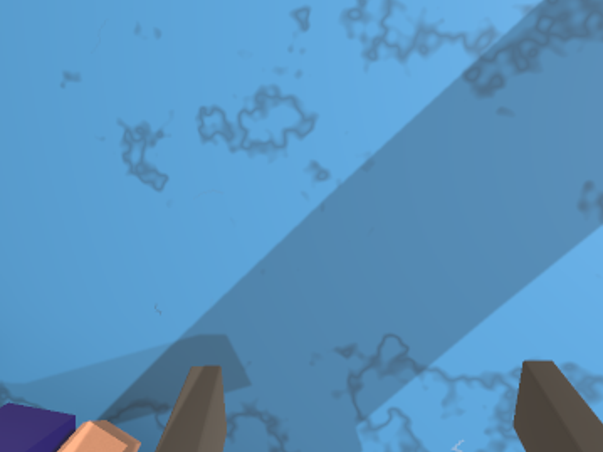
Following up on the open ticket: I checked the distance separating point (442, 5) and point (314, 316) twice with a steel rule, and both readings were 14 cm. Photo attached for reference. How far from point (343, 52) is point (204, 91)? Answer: 6.4 cm
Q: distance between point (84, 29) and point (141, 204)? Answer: 8.4 cm
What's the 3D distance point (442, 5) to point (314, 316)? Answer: 14 cm
